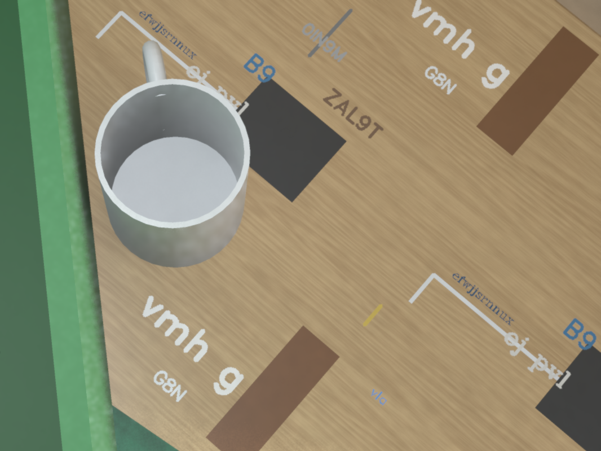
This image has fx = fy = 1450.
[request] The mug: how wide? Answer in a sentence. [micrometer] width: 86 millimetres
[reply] Width-wise, the mug comes in at 86 millimetres.
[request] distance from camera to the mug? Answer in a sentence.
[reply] Relative to the camera, the mug sits at a depth of 843 millimetres.
